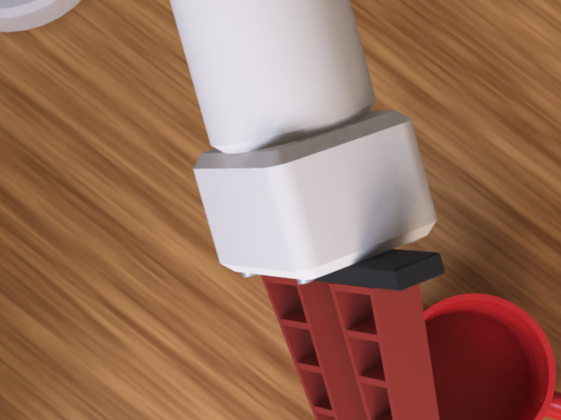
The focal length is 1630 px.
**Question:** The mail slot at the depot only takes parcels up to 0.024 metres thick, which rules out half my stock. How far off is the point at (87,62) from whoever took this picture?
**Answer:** 0.844 metres

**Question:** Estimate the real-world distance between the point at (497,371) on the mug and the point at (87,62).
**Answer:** 0.264 metres

